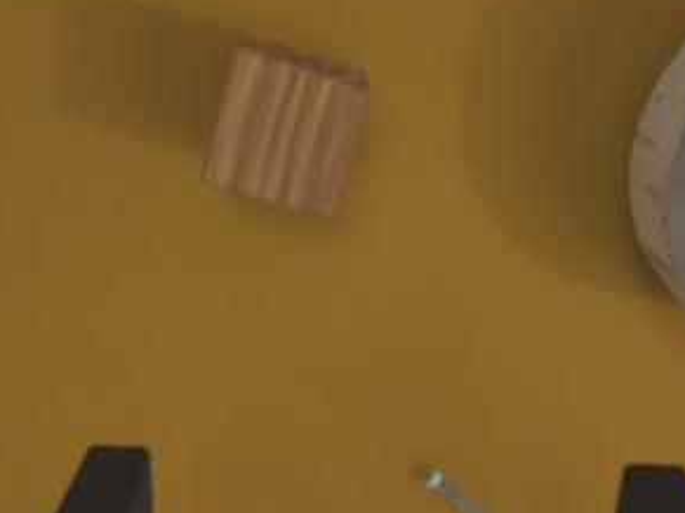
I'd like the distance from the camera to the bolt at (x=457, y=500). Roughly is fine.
about 0.25 metres
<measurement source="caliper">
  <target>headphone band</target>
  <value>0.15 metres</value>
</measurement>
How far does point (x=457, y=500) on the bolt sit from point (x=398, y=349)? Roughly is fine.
about 0.05 metres
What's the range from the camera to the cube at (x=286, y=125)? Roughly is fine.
about 0.19 metres
